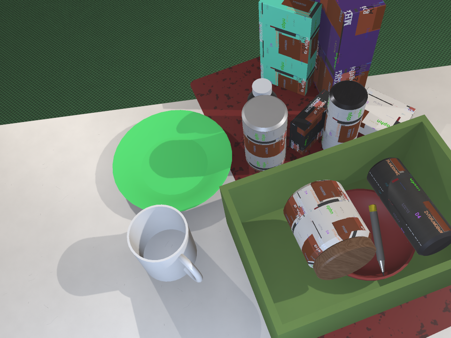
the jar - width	8.3 cm
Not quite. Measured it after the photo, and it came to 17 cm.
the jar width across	17 cm
